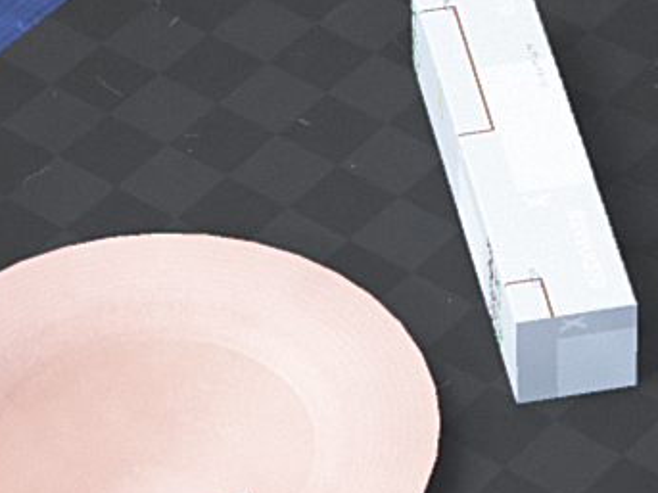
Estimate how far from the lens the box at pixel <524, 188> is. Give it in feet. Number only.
5.3

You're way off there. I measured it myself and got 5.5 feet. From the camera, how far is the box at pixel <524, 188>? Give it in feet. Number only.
5.5

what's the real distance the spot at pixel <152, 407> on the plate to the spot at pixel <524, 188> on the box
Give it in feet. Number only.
0.5

